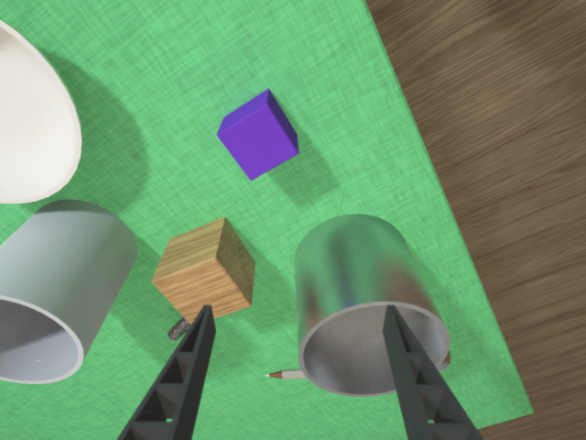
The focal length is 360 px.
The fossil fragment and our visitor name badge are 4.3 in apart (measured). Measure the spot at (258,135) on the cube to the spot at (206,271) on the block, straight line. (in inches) 3.7 in or so.
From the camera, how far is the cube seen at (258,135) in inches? About 7.7 in from the camera.
